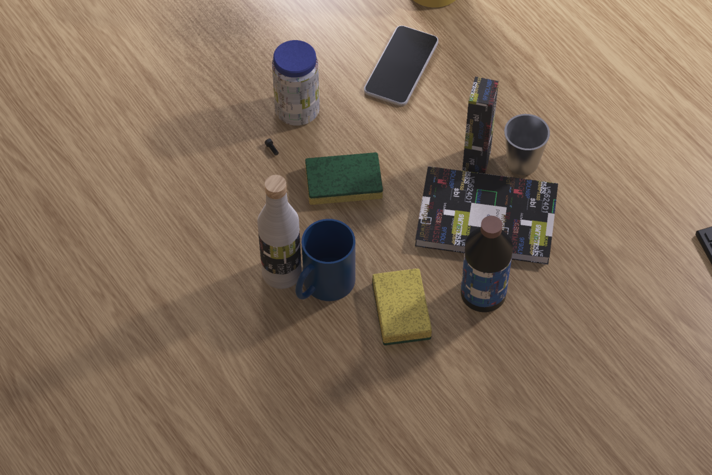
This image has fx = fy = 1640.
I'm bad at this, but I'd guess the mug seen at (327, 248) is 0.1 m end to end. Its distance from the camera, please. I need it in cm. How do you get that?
Physical size: about 12.6 cm
Edge pixels: (324, 300), (329, 218)
Apparent size = sqrt((329 - 324)^2 + (300 - 218)^2) = 82 px
Distance = focal length * physical size / apparent size = 1640 * 12.6 / 82 = 252.0 cm
